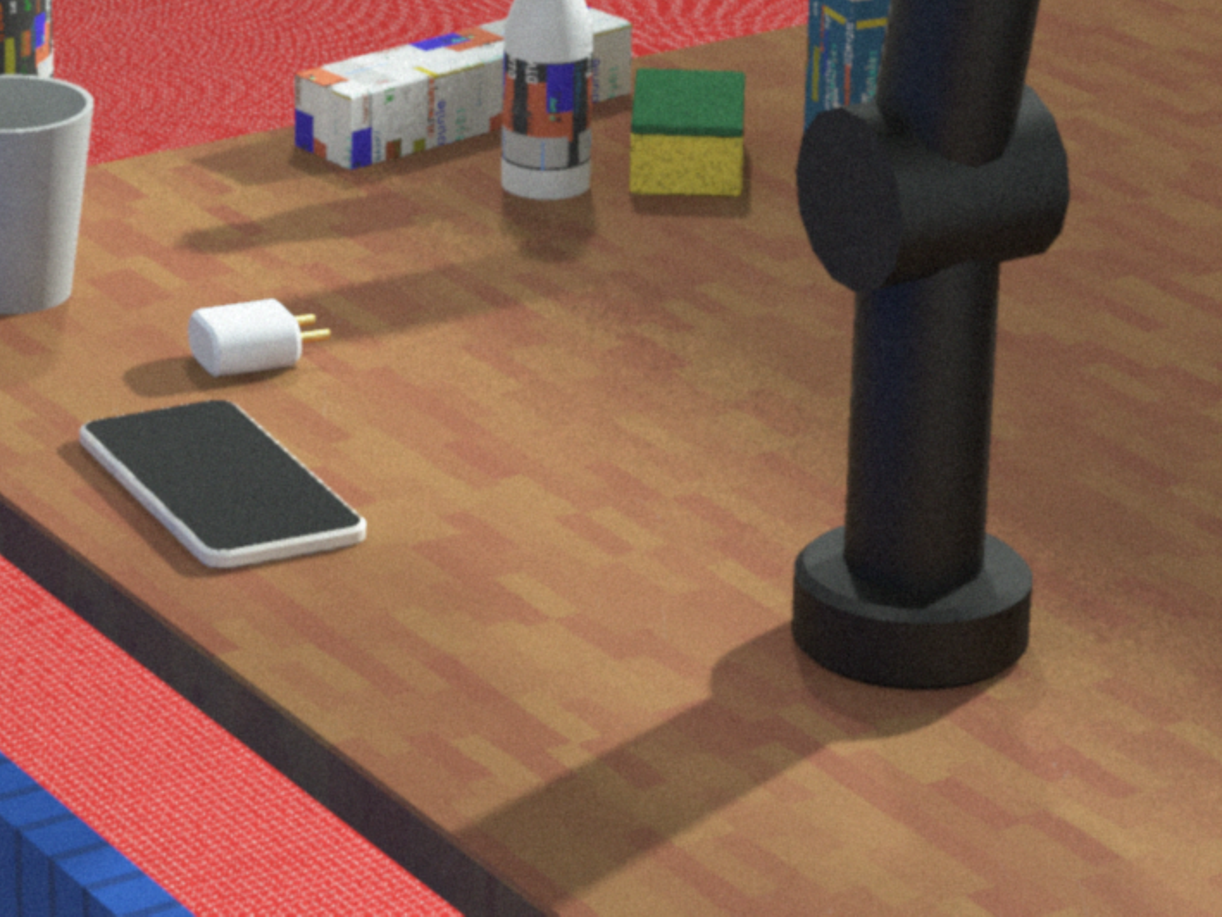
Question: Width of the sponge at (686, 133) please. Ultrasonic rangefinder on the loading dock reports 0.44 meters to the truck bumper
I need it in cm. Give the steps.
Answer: Depth: about 244.5 cm
Endpoints: (631, 130), (741, 134)
Apparent size = sqrt((741 - 631)^2 + (134 - 130)^2) = 110 px
Focal length: about 4970 px
Physical size = depth * apparent size / focal length = 244.5 * 110 / 4970 = 5.4 cm
